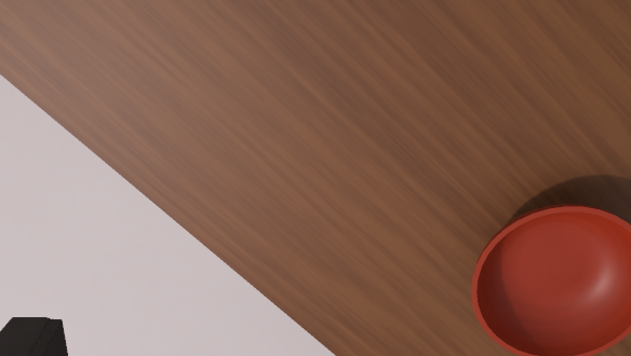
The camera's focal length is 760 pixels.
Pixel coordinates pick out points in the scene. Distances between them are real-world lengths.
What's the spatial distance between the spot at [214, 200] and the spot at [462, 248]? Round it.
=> Around 14 centimeters
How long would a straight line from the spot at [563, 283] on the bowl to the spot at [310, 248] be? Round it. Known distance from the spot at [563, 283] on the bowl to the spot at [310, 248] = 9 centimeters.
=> 9 centimeters
